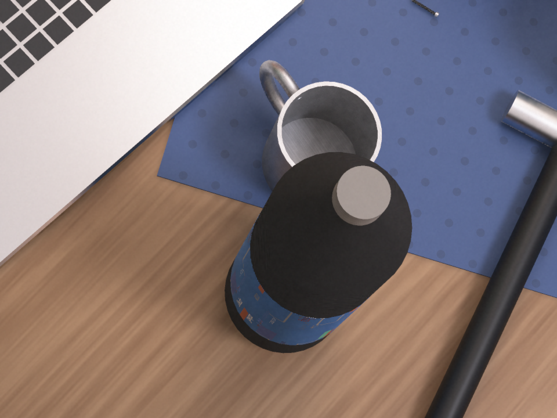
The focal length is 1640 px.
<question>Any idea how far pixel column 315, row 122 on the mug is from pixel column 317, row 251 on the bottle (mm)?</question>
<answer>Roughly 299 mm.</answer>
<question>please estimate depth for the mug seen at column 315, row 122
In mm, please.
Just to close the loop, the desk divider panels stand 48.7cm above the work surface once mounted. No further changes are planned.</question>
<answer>1222 mm from the camera.</answer>
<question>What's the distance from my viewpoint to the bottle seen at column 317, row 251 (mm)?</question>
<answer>Estimated at 936 mm.</answer>
